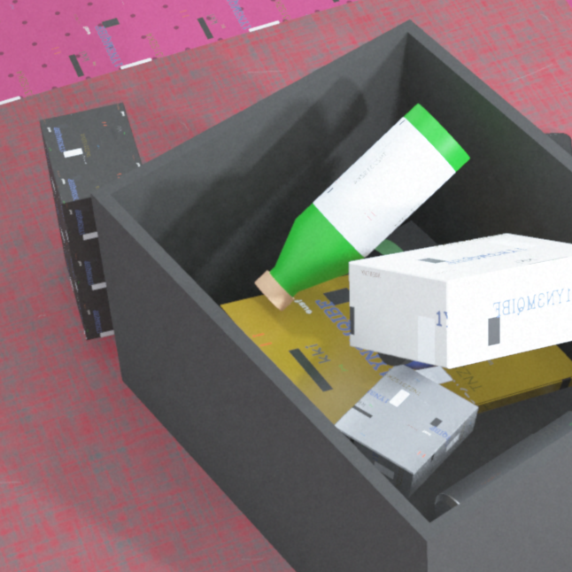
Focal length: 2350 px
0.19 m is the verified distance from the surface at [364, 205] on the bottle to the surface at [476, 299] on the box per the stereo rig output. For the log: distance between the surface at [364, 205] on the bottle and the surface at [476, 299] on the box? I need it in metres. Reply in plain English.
Taking depth into account, the surface at [364, 205] on the bottle and the surface at [476, 299] on the box are 0.19 m apart.
